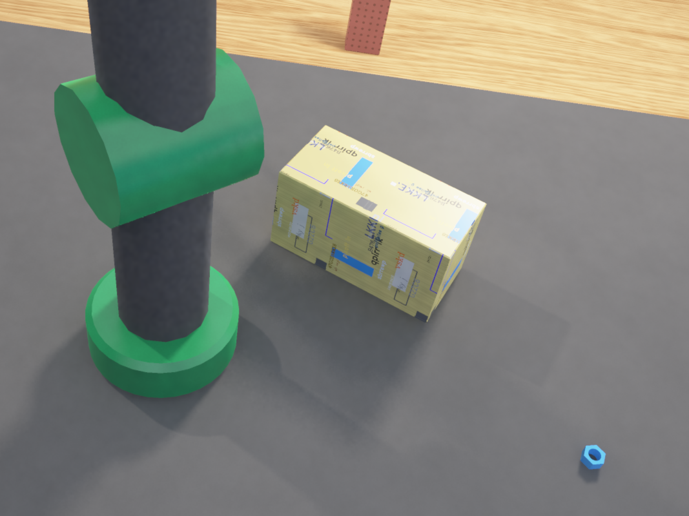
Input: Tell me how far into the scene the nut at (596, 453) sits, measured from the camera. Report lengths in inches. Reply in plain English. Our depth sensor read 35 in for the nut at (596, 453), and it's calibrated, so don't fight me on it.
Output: The nut at (596, 453) sits 35 in from the camera.
